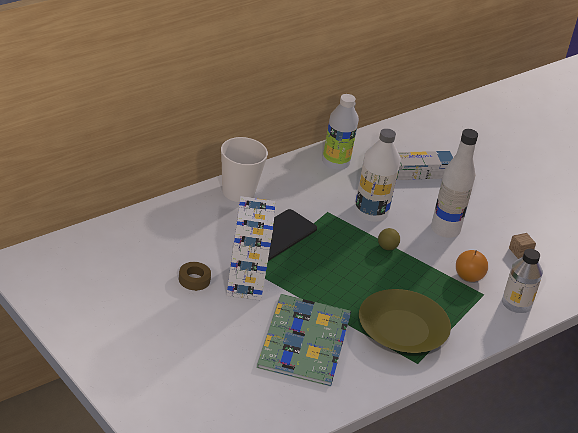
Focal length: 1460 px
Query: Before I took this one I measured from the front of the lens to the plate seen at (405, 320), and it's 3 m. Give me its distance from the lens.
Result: 3 m
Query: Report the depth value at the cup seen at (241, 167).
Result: 3.16 m
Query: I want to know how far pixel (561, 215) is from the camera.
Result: 3.37 m
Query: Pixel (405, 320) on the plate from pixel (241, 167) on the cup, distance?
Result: 0.5 m
